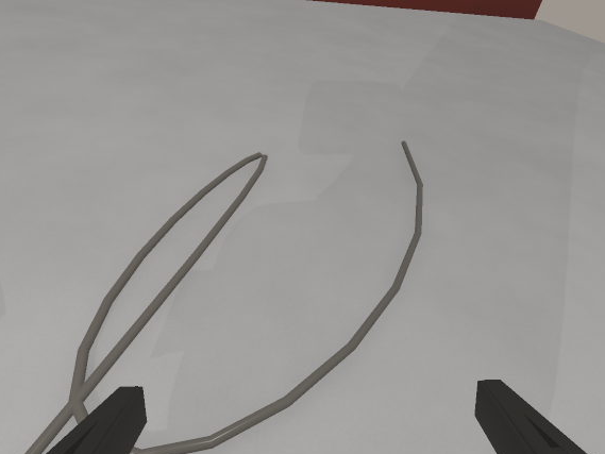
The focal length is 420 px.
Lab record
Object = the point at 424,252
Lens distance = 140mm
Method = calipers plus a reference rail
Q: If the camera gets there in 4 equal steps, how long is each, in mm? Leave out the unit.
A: 35
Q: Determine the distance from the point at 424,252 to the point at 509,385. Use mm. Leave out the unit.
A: 50
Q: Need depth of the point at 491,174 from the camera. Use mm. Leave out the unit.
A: 191
